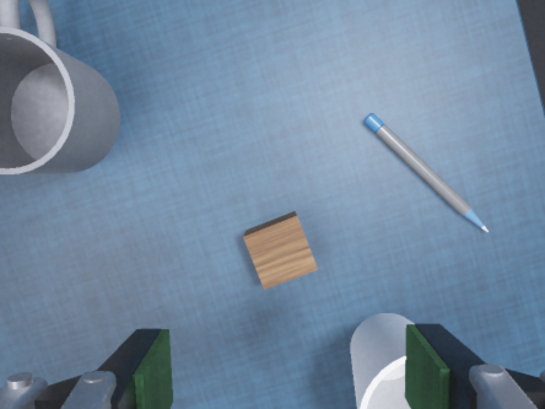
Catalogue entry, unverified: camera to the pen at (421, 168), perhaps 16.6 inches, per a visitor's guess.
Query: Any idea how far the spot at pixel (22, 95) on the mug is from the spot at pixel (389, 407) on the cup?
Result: Around 12 inches
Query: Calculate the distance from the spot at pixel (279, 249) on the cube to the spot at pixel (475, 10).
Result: Around 7.7 inches
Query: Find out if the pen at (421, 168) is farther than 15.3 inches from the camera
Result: No
